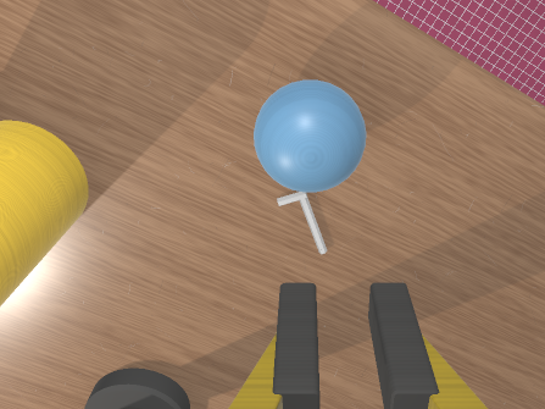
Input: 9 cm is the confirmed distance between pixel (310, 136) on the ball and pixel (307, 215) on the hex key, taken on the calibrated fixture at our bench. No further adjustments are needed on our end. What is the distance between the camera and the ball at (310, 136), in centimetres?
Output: 20.9 cm.
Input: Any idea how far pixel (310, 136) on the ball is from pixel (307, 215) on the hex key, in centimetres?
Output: 9 cm.
